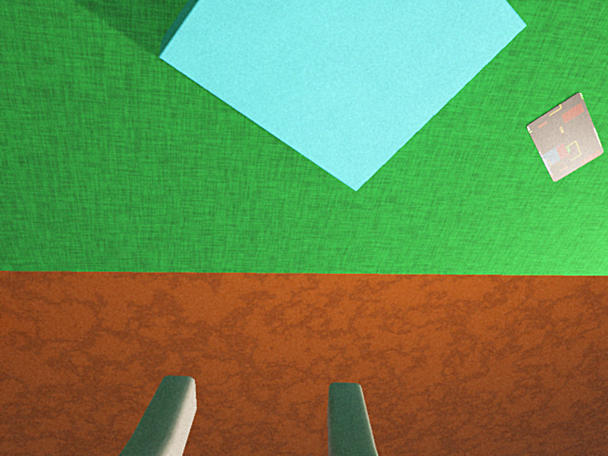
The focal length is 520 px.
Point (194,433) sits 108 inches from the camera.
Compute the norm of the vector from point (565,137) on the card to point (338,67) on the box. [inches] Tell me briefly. Straight line: 12 inches.
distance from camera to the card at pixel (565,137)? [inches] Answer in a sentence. That's 24 inches.
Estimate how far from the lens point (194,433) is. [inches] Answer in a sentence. That's 108 inches.
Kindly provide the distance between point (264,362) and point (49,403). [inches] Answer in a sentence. I get 40 inches.
